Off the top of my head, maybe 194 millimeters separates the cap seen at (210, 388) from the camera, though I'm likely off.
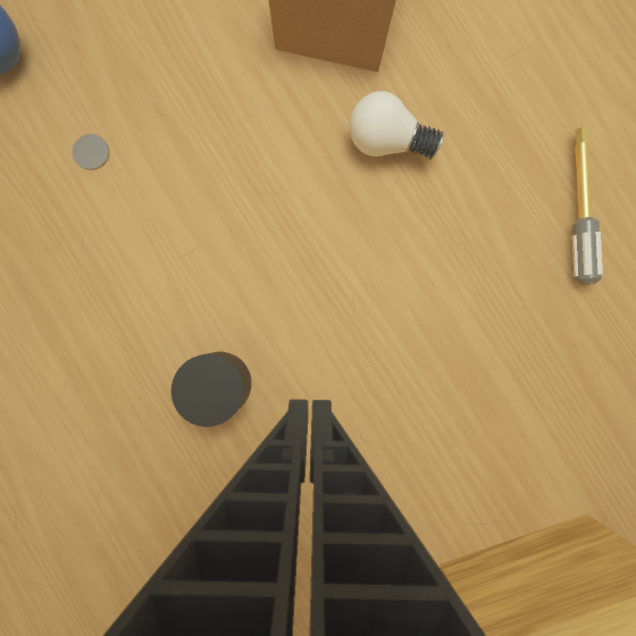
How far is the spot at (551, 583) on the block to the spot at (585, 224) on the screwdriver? 196 millimeters
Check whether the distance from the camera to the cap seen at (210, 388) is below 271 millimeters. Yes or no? yes
